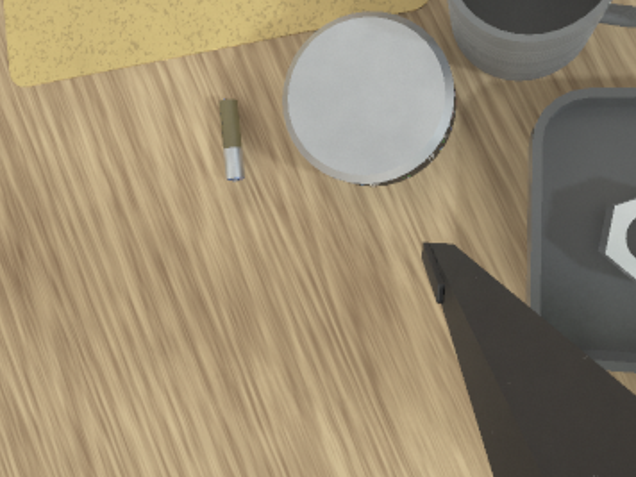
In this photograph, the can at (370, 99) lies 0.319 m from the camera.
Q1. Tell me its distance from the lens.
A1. 0.319 m

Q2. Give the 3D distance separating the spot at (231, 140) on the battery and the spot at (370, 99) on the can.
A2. 0.086 m

